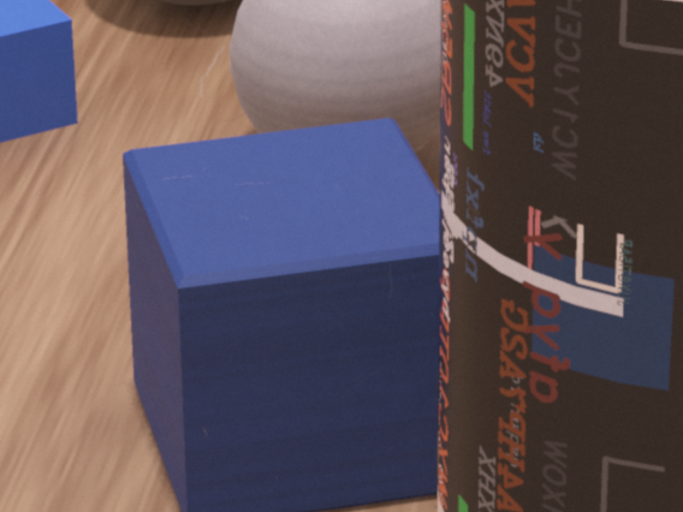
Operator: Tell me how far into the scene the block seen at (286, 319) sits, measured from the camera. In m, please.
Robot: Around 0.4 metres.
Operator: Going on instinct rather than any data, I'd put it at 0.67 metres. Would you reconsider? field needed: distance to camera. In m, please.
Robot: Around 0.4 metres.
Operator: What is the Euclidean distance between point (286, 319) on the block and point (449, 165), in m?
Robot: Around 0.08 metres.
